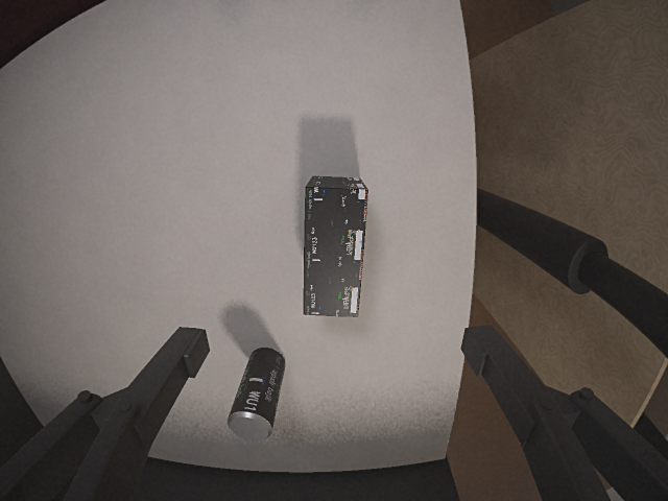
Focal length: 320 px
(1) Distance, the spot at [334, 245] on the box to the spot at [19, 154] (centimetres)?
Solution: ~55 cm
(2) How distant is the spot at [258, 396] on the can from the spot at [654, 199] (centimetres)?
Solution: ~64.3 cm
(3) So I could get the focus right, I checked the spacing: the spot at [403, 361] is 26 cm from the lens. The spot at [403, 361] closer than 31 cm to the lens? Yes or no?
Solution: yes
